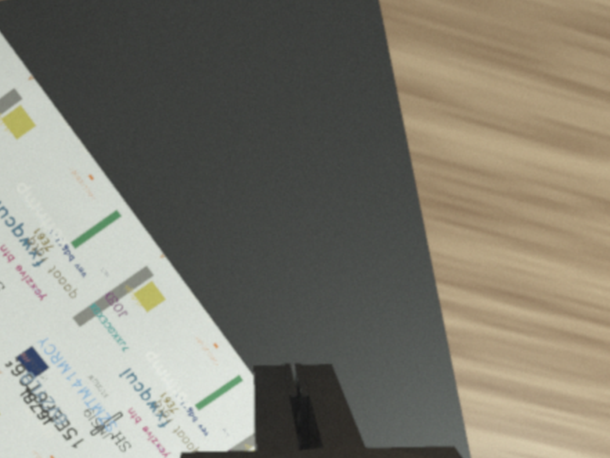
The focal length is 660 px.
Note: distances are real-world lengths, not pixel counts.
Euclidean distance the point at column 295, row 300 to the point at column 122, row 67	101mm.
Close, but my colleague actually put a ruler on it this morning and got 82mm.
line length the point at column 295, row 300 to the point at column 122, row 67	82mm.
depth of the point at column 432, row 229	197mm.
